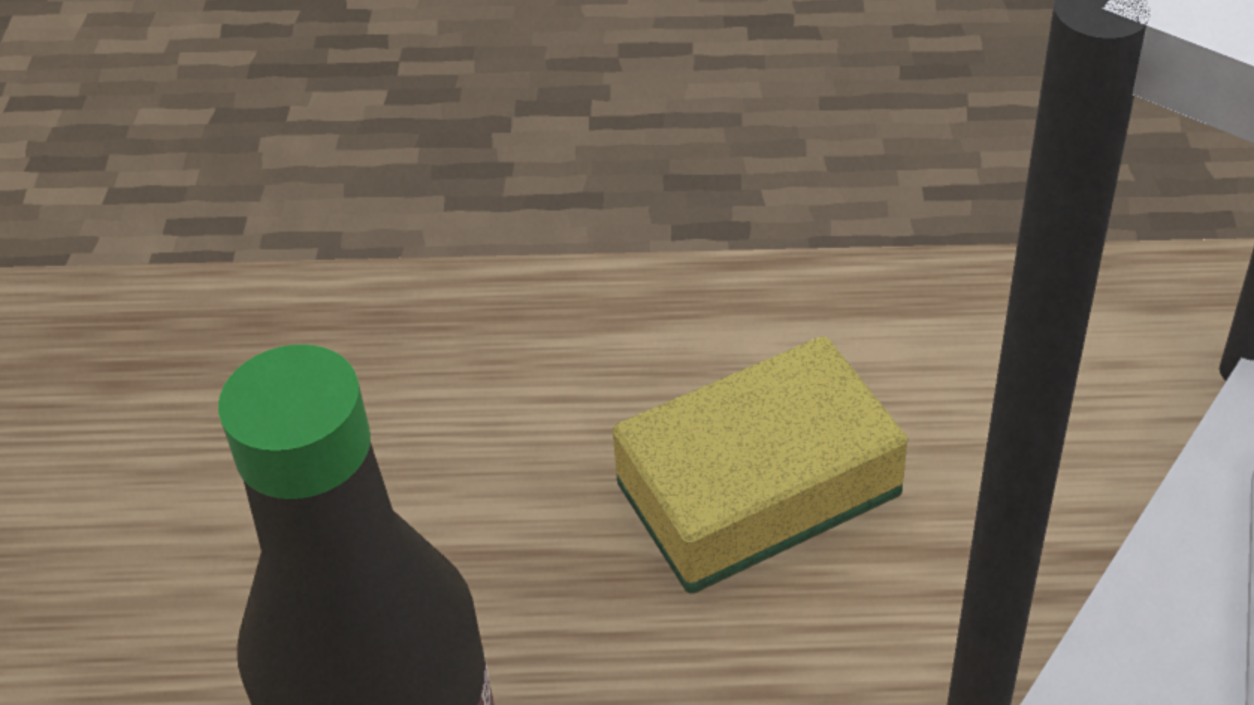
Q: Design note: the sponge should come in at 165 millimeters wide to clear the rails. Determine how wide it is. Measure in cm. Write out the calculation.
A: Depth ~ 62.9 cm
Opposite edges: (723, 378), (800, 541)
Apparent size = sqrt((800 - 723)**2 + (541 - 378)**2) = 180 px
Focal length ~ 1740 px
Real size = depth * apparent size / focal length = 62.9 * 180 / 1740 = 6.5 cm
